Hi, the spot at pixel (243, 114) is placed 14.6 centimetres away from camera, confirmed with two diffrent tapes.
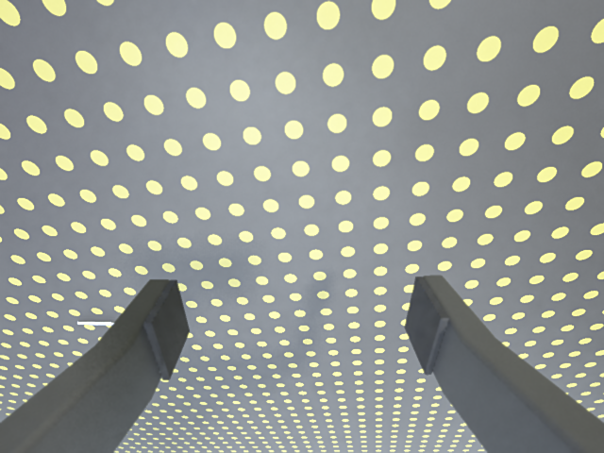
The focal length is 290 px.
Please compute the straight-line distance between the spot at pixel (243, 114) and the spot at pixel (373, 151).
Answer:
7.1 centimetres
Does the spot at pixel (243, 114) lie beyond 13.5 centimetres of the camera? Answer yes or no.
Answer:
Yes
